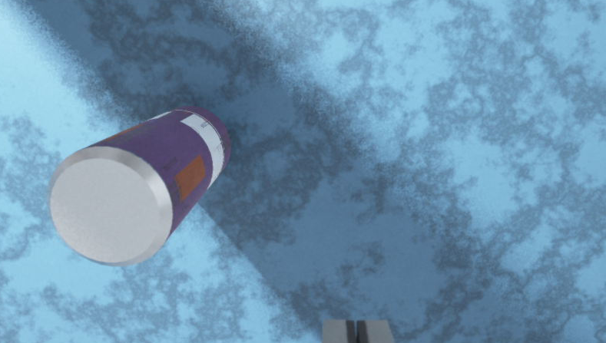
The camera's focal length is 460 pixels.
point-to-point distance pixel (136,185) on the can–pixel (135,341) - 23 cm
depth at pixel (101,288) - 35 cm
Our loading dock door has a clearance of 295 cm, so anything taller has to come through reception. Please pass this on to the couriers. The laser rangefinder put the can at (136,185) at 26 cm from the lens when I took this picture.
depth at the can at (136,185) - 26 cm
